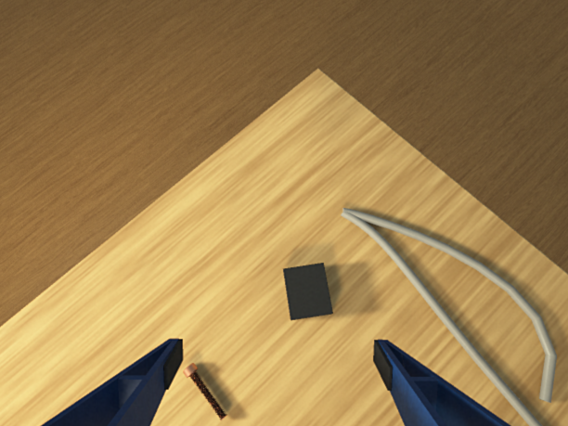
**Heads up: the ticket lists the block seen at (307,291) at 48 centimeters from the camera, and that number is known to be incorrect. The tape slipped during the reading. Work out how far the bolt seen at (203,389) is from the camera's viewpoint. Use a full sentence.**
Measured from the camera, the bolt seen at (203,389) is 24 centimeters away.

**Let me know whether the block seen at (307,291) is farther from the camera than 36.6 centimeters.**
no

